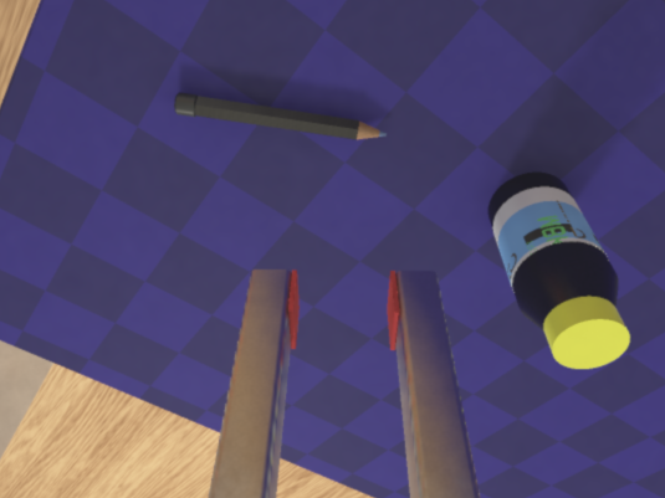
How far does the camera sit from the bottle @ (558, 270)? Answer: 23.4 cm.
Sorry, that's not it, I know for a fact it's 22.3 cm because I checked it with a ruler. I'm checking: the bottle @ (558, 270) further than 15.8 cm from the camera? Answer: Yes.
